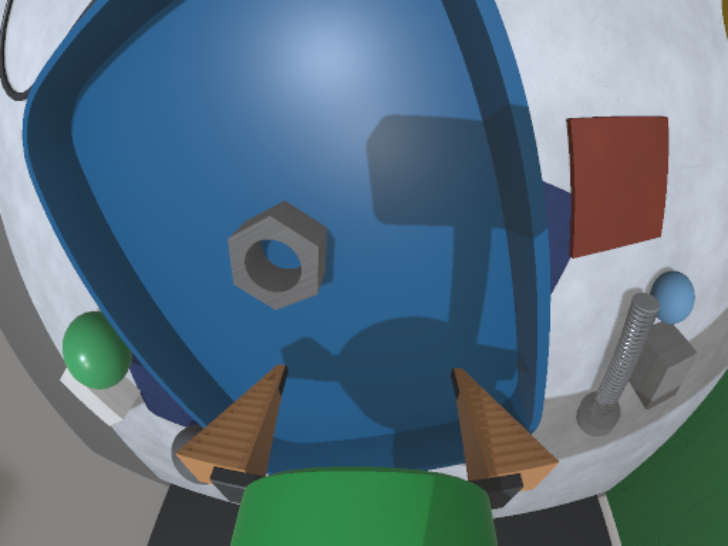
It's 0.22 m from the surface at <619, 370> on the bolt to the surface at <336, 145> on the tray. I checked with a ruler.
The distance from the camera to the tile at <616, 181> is 0.11 m.
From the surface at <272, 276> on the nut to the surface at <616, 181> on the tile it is 0.18 m.
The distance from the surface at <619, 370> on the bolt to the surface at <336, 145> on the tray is 0.22 m.
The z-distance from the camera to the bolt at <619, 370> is 0.15 m.
